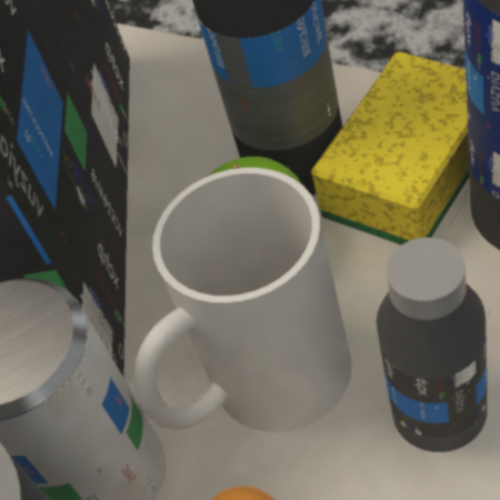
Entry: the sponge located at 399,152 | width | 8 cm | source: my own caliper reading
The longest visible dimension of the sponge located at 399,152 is 11 cm.
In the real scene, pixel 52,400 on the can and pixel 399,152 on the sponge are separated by 27 cm, point to point.
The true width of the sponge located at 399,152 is 8 cm.
